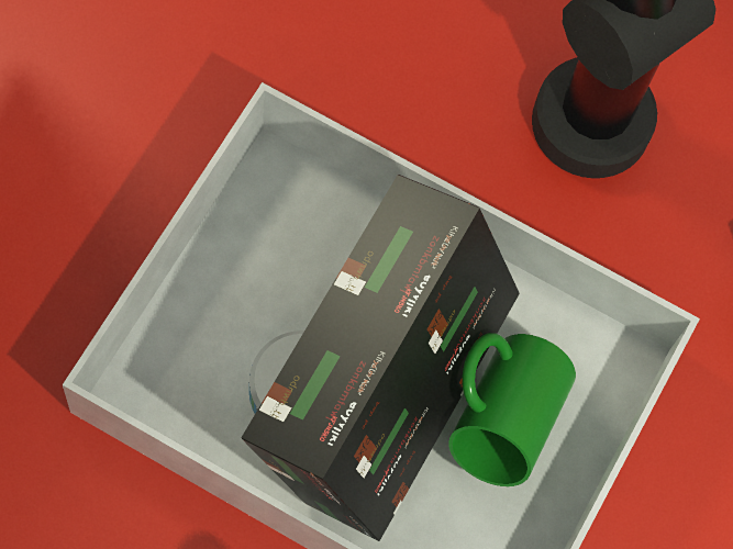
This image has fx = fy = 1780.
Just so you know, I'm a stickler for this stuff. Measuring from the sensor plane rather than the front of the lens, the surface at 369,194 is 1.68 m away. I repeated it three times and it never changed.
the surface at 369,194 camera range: 1.68 m
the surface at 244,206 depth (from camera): 1.67 m
